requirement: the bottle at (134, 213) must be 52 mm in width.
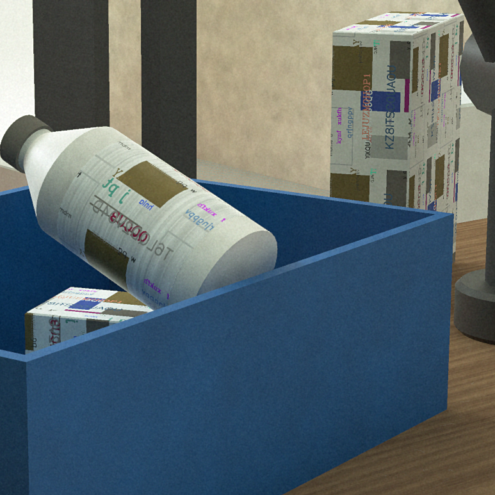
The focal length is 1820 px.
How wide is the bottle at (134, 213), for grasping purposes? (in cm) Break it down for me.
Distance ≈ 95.9 cm
Edge pixels: (94, 267), (164, 162)
Size in pixels = √((164 - 94)² + (267 - 162)²) = 126 px
Real size = distance × size in pixels / focal length = 95.9 × 126 / 1820 = 6.6 cm
